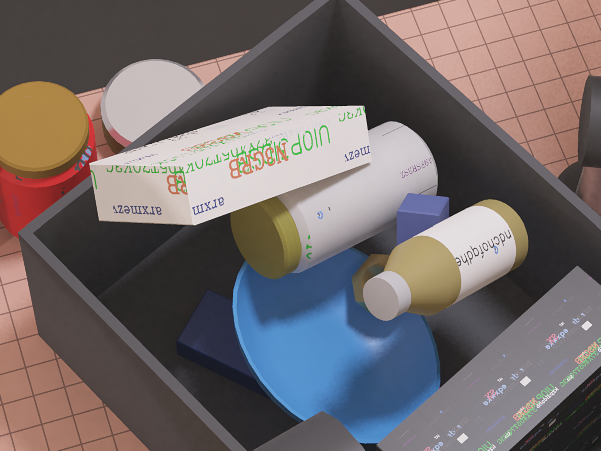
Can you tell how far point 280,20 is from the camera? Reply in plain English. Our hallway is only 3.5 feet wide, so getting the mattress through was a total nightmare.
The range from the camera to point 280,20 is 8 feet.
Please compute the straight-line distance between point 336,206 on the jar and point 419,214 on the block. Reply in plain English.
In the real scene, point 336,206 on the jar and point 419,214 on the block are separated by 0.2 feet, point to point.
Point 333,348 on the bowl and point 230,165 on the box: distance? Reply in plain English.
Measured in 3D, the distance from point 333,348 on the bowl to point 230,165 on the box is 0.7 feet.
